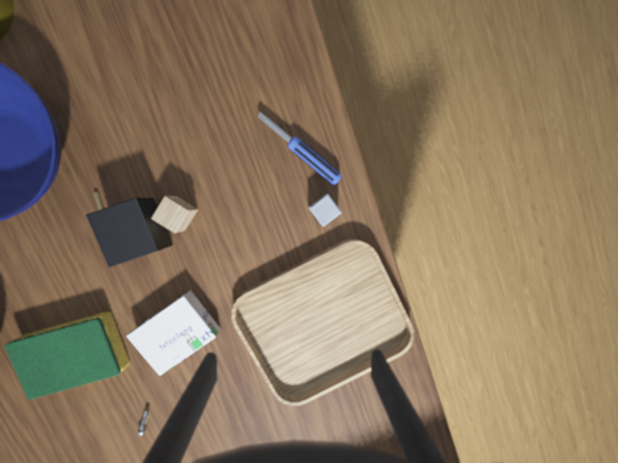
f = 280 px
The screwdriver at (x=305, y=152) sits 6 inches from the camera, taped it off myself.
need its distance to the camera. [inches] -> 6 inches
